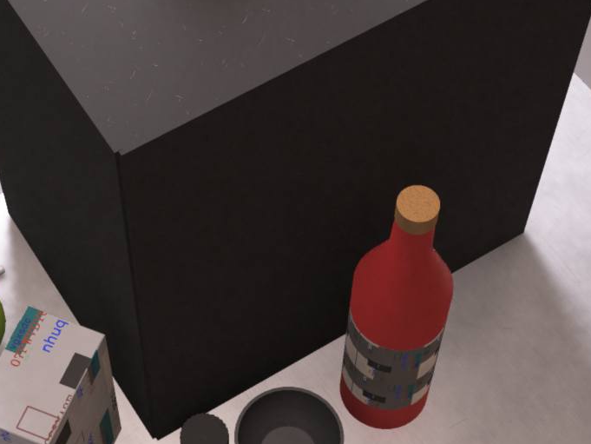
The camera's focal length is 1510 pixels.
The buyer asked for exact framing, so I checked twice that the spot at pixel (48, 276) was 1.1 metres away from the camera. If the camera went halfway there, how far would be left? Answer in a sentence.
That would be 0.55 metres.
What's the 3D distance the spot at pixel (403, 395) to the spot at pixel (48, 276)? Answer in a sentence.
Between the spot at pixel (403, 395) and the spot at pixel (48, 276), the distance is 0.282 metres.
